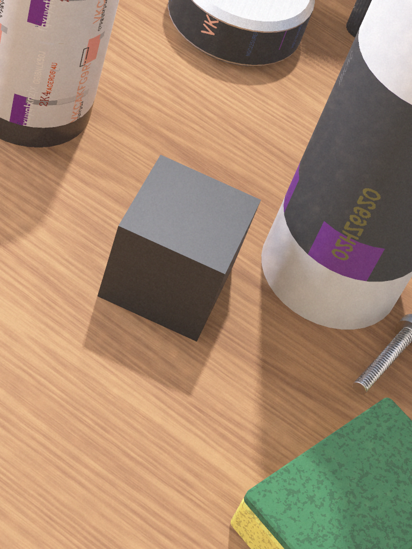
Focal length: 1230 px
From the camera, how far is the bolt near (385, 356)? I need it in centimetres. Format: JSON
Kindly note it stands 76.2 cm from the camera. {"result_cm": 76.2}
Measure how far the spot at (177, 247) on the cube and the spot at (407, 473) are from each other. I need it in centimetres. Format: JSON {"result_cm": 18.1}
